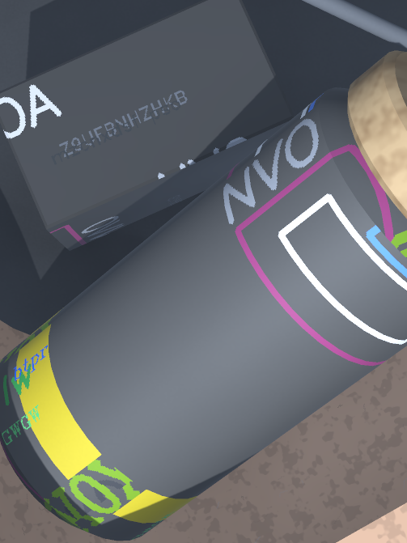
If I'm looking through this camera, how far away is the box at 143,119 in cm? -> The depth is 49 centimetres.
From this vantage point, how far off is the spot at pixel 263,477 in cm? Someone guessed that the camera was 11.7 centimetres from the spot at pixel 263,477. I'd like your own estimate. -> Its depth is about 52.4 centimetres.
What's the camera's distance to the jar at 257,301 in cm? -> Around 42.5 centimetres.
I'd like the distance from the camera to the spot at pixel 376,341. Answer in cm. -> The spot at pixel 376,341 sits about 43 centimetres away.
